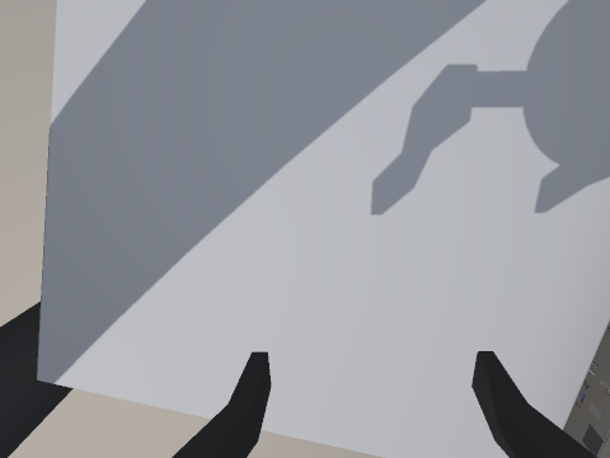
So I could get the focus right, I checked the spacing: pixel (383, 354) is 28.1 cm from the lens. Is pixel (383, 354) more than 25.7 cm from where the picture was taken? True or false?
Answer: True.
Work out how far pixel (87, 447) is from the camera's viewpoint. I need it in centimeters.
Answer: Roughly 152.1 cm.
